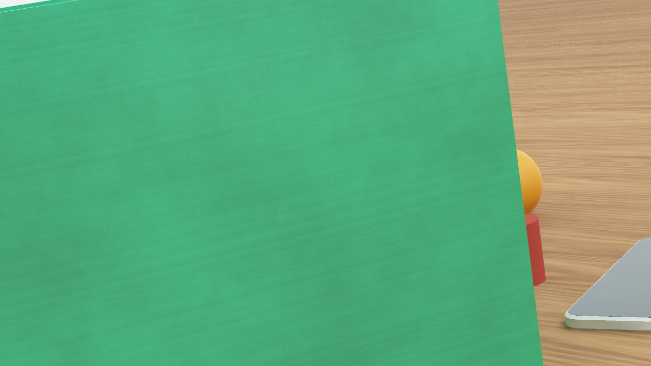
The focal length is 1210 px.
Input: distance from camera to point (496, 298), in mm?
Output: 571 mm.
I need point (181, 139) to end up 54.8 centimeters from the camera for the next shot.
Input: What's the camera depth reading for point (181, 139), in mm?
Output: 501 mm.
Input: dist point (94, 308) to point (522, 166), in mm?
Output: 482 mm.
